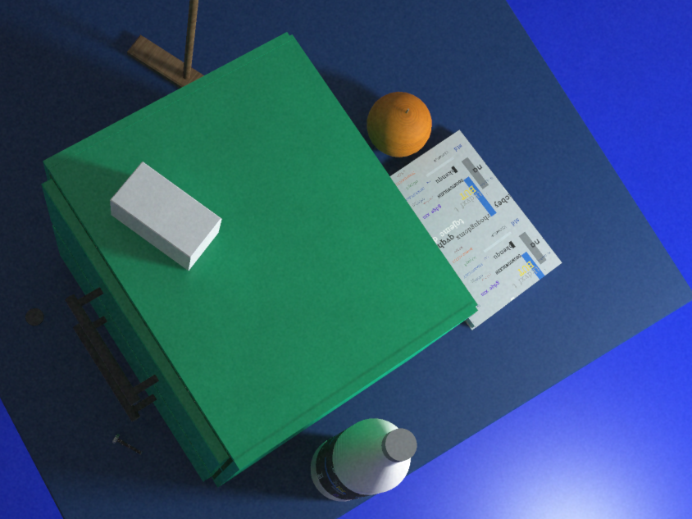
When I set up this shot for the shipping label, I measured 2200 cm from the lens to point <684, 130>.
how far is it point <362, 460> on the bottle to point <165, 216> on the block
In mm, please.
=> around 311 mm
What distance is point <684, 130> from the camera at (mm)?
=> Roughly 2209 mm. The 2200 cm figure must have the wrong number or unit.
